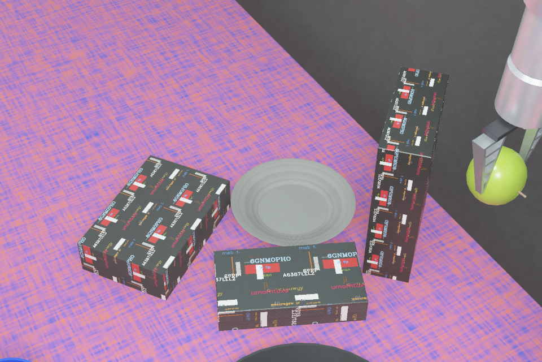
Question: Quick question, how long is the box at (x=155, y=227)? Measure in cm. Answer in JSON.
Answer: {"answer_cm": 18.5}

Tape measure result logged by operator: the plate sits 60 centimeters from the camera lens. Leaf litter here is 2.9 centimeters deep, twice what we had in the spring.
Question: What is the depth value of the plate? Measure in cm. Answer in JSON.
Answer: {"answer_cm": 60}

